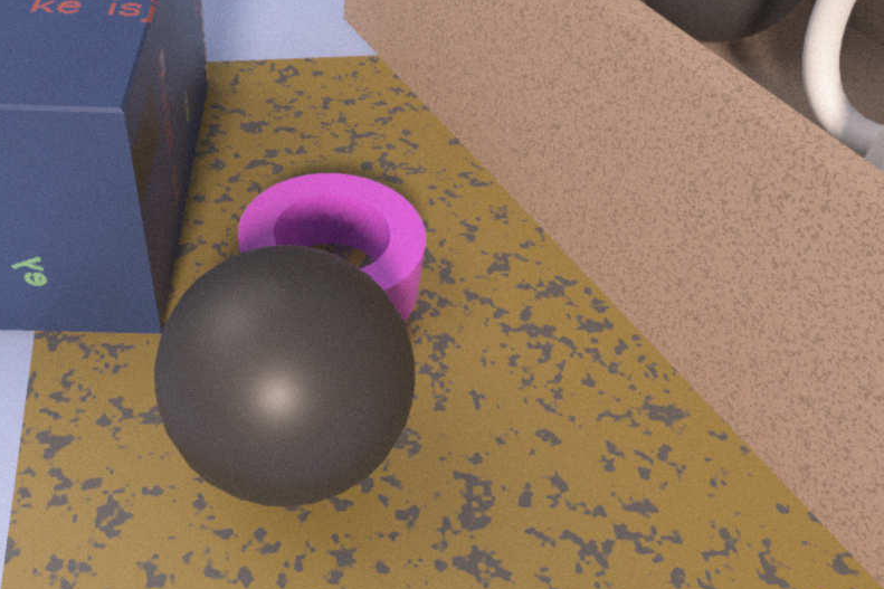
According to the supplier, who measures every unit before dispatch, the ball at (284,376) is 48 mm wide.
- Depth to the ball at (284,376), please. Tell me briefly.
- 149 mm.
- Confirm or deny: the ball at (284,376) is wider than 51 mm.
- no
